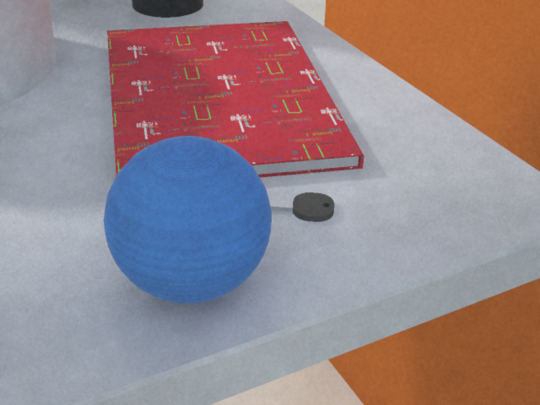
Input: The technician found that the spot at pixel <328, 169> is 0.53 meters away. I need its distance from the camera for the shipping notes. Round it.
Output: 0.53 meters.
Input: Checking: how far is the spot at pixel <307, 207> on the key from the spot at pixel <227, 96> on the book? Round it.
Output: 0.15 meters.
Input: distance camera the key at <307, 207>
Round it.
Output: 0.49 meters.
